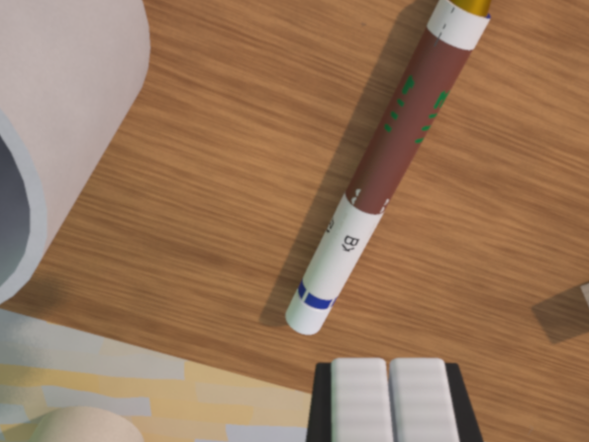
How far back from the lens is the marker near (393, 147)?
17.4 cm.
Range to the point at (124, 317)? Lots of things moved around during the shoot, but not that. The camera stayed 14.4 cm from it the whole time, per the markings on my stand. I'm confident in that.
14.4 cm.
